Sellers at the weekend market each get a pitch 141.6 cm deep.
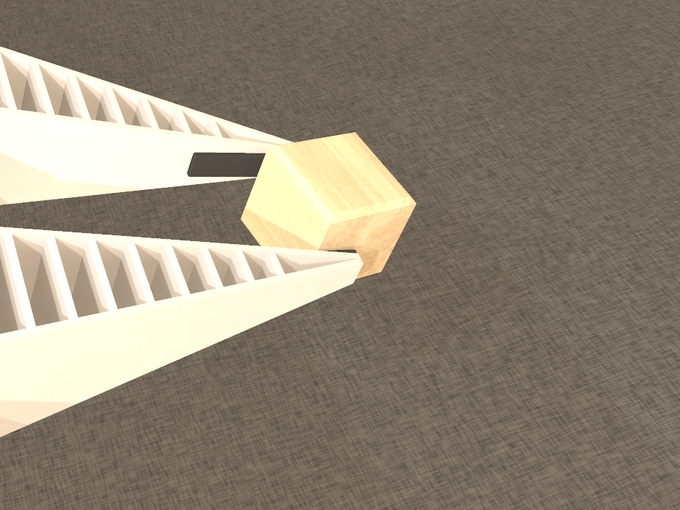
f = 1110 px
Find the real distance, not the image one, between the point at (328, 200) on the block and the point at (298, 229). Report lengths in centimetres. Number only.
1
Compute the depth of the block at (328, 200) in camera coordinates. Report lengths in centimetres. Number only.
22.9
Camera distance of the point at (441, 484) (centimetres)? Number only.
108.5
